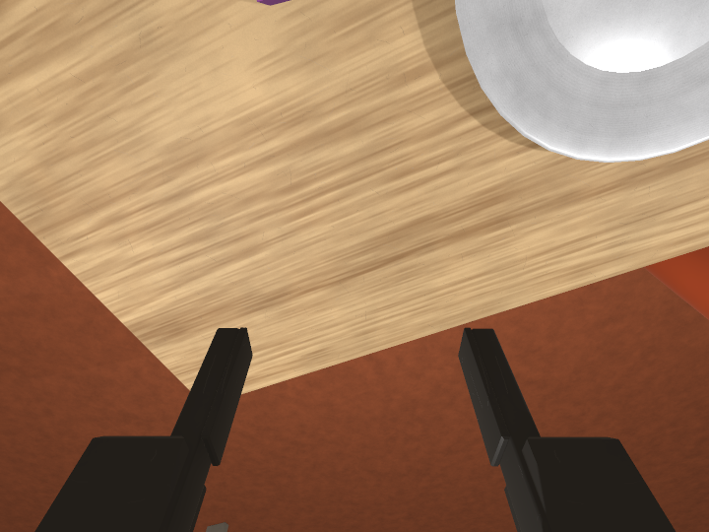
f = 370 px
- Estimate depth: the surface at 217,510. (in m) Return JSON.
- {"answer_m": 2.353}
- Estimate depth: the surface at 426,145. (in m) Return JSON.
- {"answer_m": 0.273}
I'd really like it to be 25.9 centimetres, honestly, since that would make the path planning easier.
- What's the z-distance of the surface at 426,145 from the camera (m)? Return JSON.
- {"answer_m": 0.273}
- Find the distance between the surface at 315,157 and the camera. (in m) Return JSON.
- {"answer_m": 0.277}
